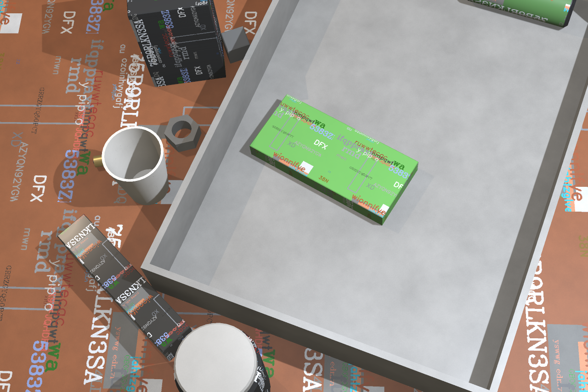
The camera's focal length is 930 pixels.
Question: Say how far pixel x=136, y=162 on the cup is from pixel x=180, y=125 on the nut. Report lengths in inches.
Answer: approximately 3 in

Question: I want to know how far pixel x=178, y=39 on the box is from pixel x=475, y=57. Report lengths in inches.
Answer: approximately 14.8 in

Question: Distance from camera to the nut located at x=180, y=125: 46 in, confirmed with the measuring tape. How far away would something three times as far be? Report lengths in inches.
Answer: 138 in

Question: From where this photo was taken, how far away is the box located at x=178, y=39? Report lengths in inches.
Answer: approximately 44 in

